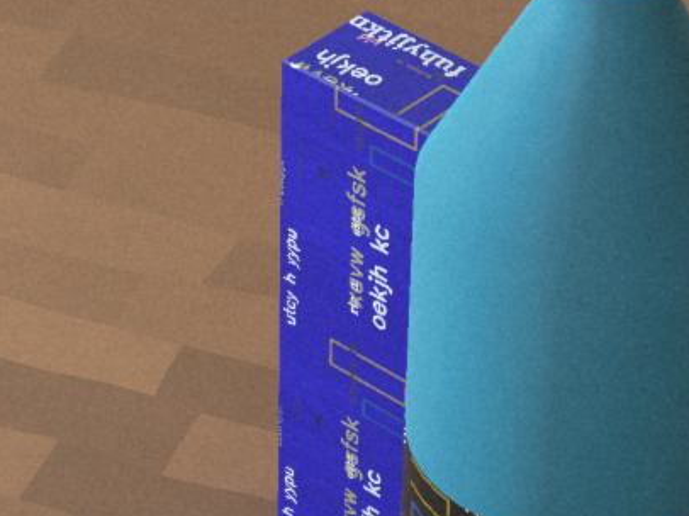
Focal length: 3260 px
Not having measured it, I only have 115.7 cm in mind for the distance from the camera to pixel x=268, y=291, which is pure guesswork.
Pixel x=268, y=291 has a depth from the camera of 113.6 cm.
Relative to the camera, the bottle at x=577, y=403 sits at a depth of 77.6 cm.
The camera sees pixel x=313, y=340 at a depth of 96.5 cm.
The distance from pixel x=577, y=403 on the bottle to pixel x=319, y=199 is 17.7 cm.
